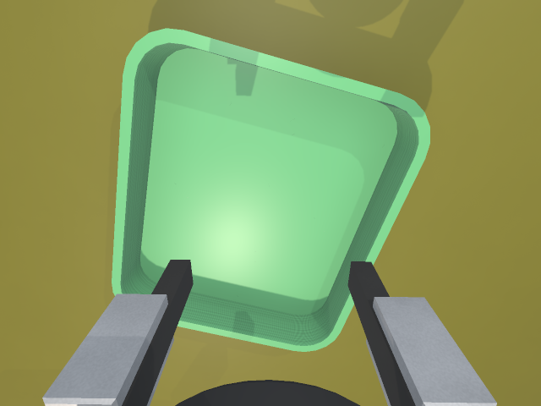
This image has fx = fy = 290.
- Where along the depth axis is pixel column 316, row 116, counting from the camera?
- 23.6 cm
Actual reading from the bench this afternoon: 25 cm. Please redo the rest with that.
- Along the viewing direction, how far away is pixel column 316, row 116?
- 25 cm
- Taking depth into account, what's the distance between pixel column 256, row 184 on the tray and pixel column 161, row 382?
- 31.7 cm
